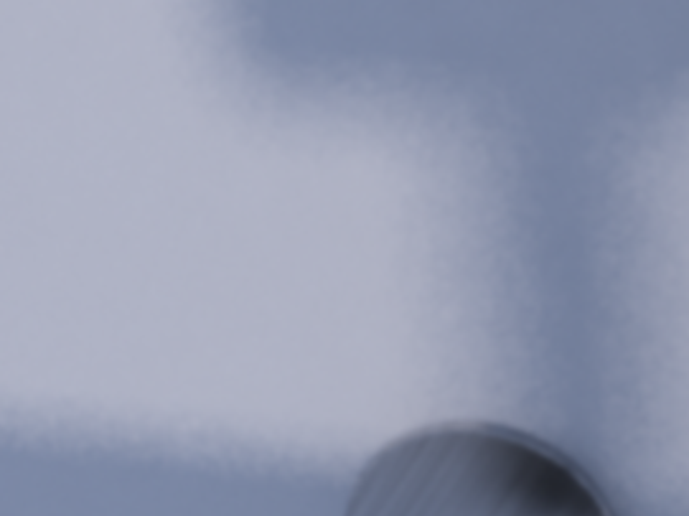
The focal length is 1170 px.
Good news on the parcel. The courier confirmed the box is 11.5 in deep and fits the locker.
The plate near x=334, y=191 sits 3.9 in from the camera.
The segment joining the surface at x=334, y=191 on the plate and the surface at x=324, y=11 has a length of 0.6 in.
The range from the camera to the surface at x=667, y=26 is 3.4 in.
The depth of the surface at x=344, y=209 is 3.9 in.
